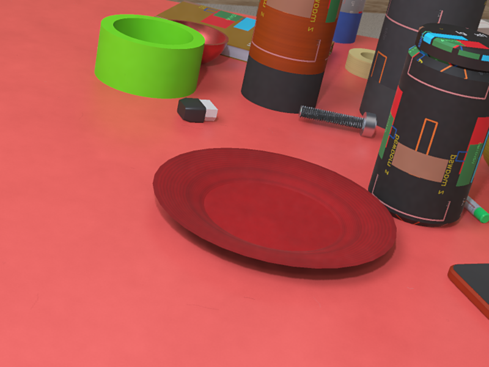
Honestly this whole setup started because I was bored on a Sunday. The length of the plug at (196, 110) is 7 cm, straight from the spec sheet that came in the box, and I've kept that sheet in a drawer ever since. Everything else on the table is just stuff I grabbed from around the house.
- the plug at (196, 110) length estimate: 7 cm
